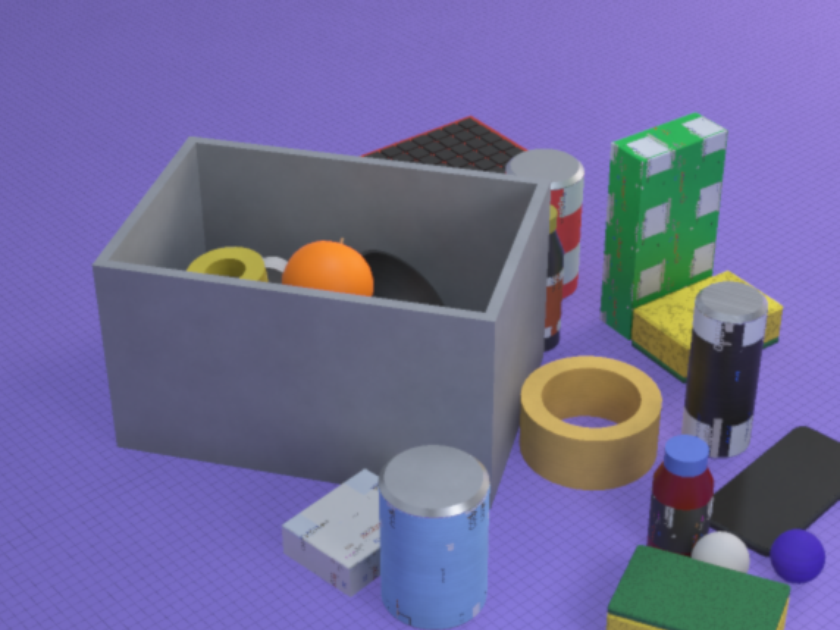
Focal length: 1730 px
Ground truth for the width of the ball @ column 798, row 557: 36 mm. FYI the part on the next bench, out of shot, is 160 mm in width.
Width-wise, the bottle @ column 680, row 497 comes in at 41 mm.
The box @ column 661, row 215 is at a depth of 1390 mm.
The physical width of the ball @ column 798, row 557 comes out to 36 mm.
